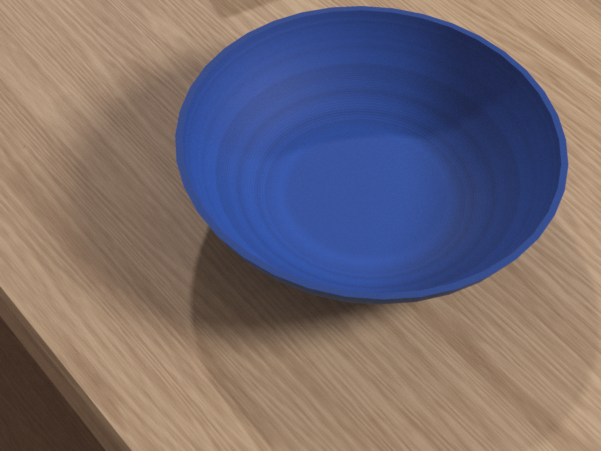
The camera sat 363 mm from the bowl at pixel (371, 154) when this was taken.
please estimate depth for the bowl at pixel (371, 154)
363 mm
